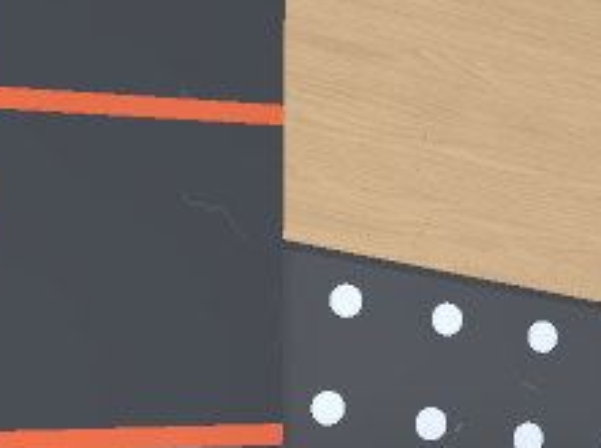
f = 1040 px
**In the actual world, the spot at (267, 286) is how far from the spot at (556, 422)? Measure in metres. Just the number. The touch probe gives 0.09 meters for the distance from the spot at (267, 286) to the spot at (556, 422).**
0.09

